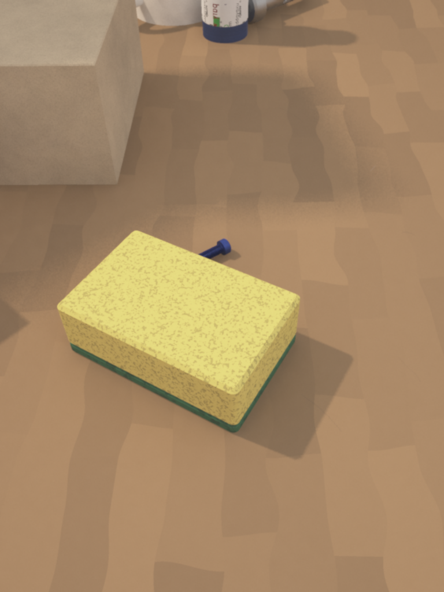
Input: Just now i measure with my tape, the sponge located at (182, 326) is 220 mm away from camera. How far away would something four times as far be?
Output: It works out to 880 mm.
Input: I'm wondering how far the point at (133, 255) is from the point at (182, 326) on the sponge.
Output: It comes to 46 mm.
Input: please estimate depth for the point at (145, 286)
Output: That's 235 mm.
